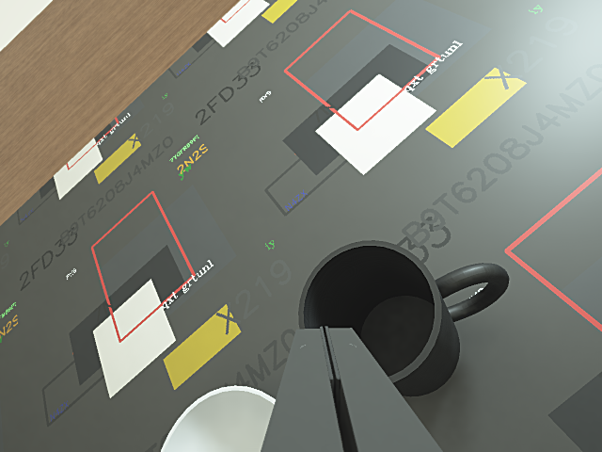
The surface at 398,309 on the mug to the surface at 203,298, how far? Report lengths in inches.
7.4 inches

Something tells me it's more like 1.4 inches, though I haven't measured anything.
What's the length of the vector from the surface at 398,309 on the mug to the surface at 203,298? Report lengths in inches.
7.4 inches

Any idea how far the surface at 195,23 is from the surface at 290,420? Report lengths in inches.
100.8 inches

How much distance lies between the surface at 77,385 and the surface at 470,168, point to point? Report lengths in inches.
16.9 inches

